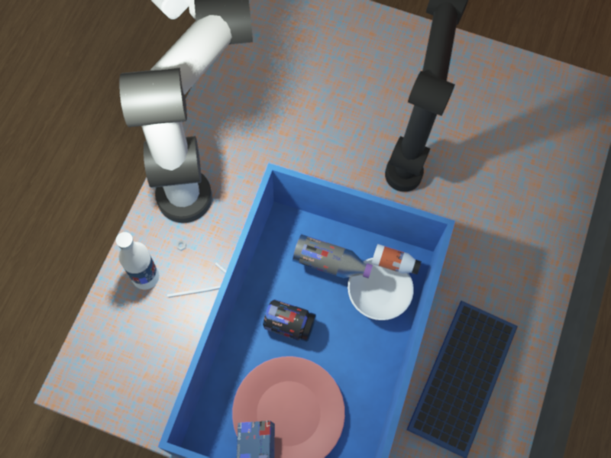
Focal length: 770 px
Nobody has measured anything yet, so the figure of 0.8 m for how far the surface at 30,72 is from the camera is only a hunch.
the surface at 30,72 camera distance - 2.7 m
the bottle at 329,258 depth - 1.6 m
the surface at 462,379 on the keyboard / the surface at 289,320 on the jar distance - 0.4 m
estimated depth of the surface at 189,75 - 1.4 m
